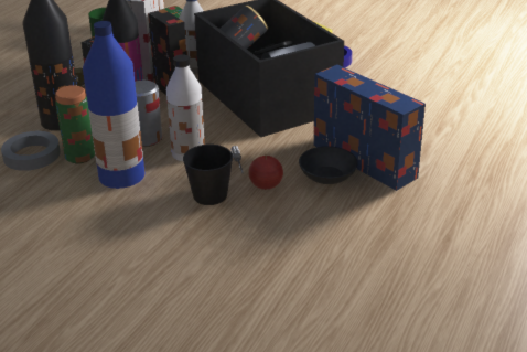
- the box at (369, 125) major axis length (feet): 0.7
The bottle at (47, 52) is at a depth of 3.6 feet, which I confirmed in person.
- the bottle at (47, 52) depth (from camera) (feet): 3.6
